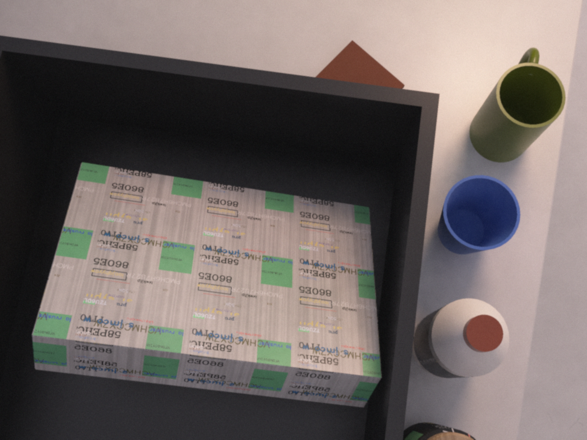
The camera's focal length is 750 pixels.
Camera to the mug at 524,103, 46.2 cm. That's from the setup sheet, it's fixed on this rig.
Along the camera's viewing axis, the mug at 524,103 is 46.2 cm out.
